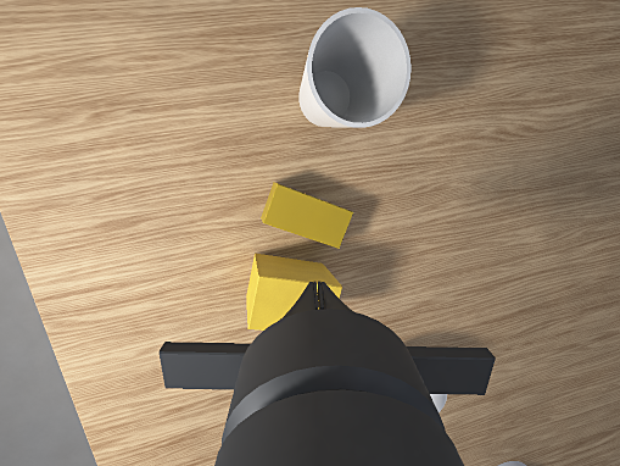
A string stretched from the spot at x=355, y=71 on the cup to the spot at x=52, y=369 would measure 151.3 cm.
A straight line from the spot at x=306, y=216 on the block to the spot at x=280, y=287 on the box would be 6.4 cm long.
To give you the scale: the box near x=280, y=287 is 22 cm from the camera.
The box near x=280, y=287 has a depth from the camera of 22 cm.
